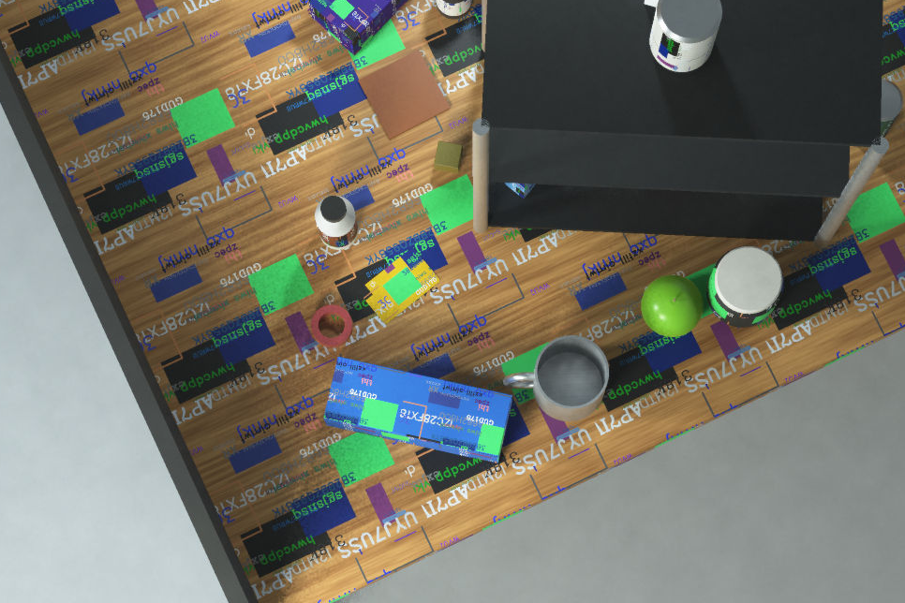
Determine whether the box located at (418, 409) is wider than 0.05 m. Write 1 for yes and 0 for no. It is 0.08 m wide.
1

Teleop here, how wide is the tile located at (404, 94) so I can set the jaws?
0.08 m.

